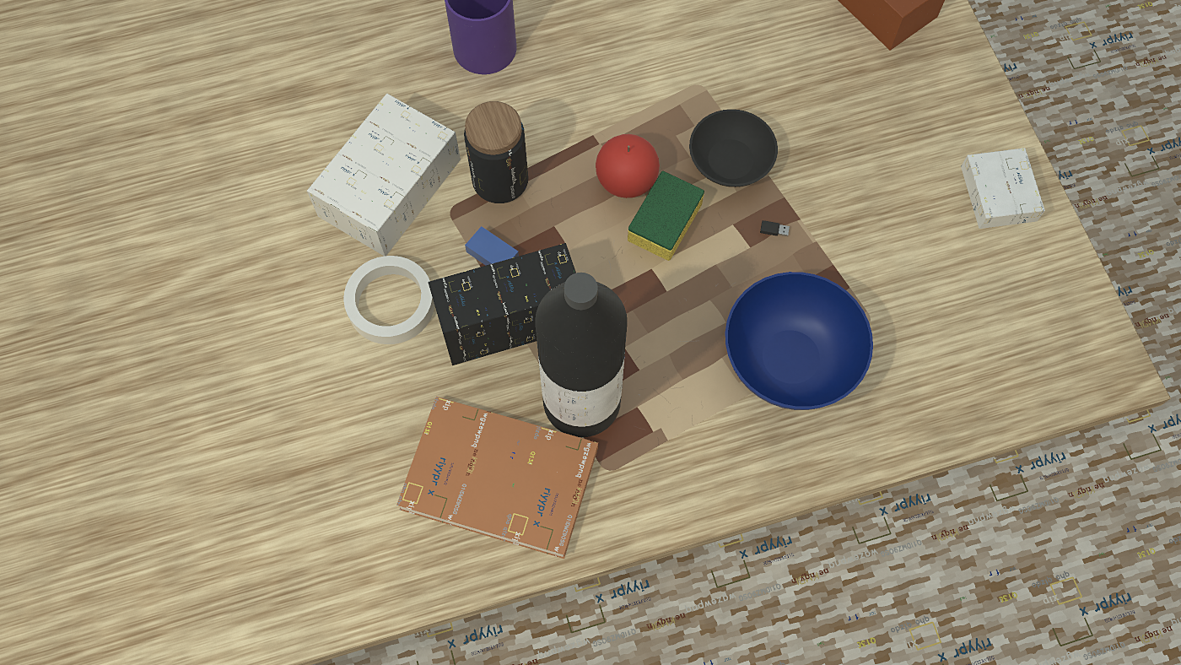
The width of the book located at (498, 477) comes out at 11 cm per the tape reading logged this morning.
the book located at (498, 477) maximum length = 16 cm.
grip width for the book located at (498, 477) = 11 cm.
